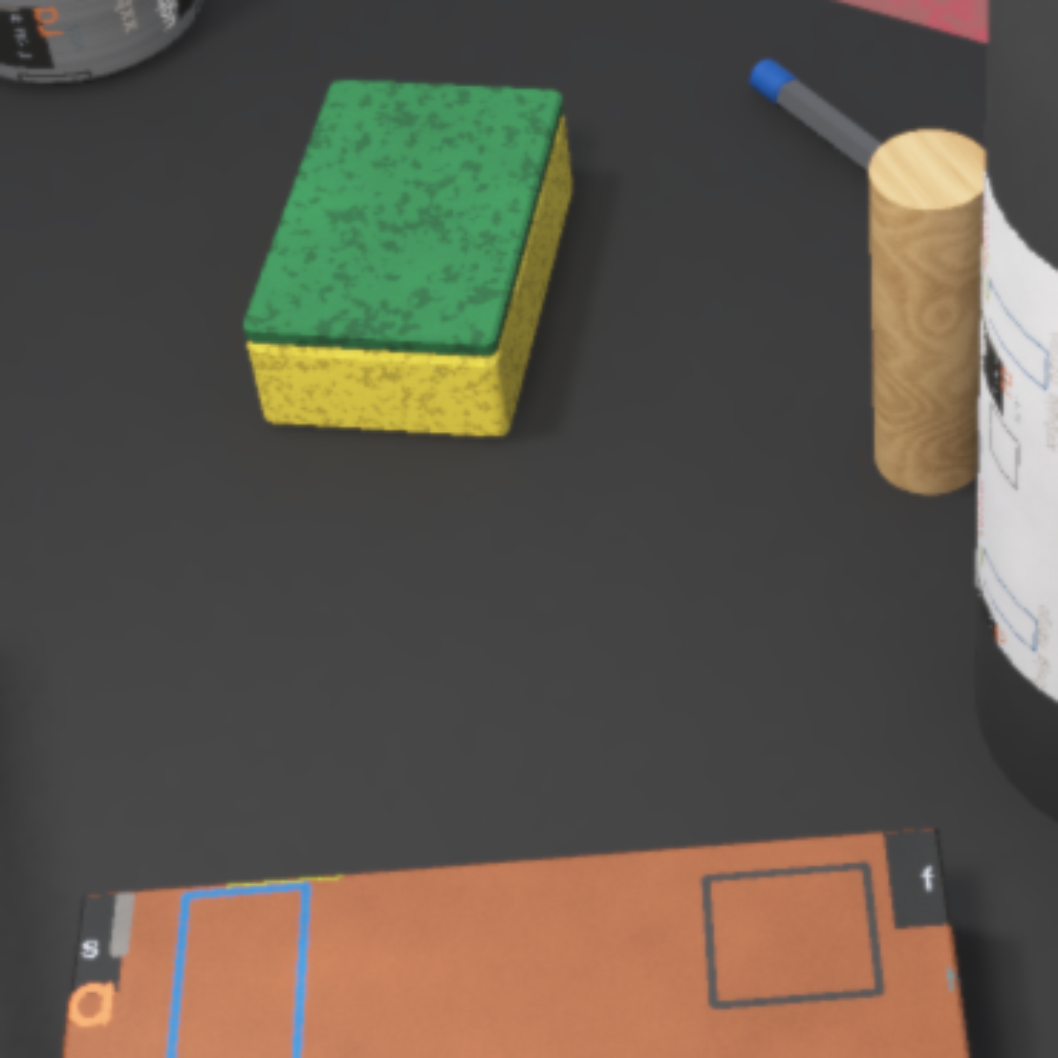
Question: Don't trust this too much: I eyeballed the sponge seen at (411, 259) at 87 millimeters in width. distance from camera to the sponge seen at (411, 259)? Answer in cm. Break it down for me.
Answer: Real size: about 6.6 cm
Edge pixels: (282, 221), (543, 289)
Apparent size = sqrt((543 - 282)^2 + (289 - 221)^2) = 270 px
Focal length: about 2840 px
Depth = focal length * real size / apparent size = 2840 * 6.6 / 270 = 69.4 cm
